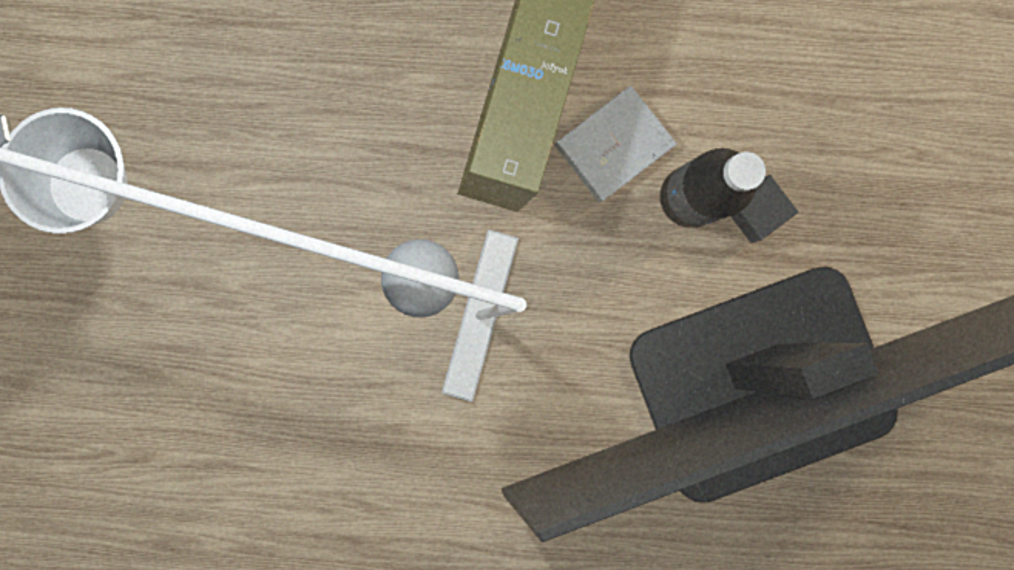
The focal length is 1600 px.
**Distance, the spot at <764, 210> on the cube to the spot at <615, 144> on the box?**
0.5 feet

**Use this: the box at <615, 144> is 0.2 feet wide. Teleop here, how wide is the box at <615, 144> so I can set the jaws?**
0.2 feet

